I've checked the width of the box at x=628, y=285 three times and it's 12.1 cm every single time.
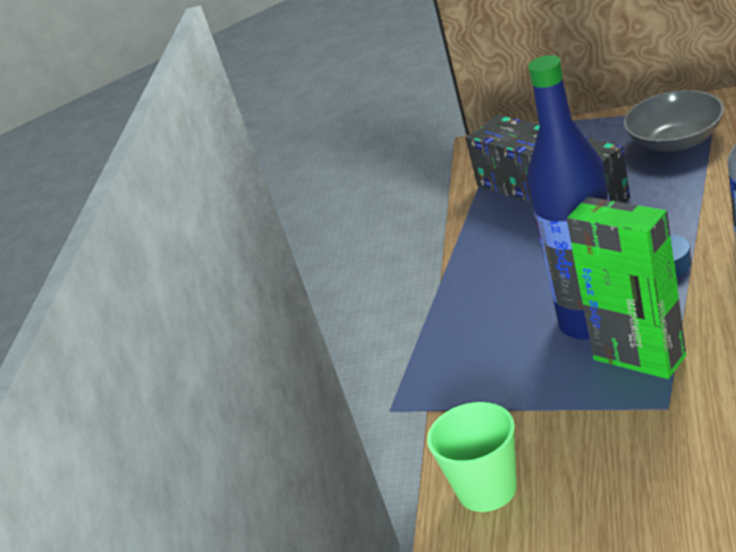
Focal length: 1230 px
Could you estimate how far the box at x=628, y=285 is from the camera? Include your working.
Physical size ≈ 12.1 cm (from the question)
Opposite edges: (582, 294), (676, 281)
Size in the image = √((676 - 582)² + (294 - 281)²) = 95 px
Distance from the camera = focal length × physical size / size in the image = 1230 × 12.1 / 95 = 156.7 cm
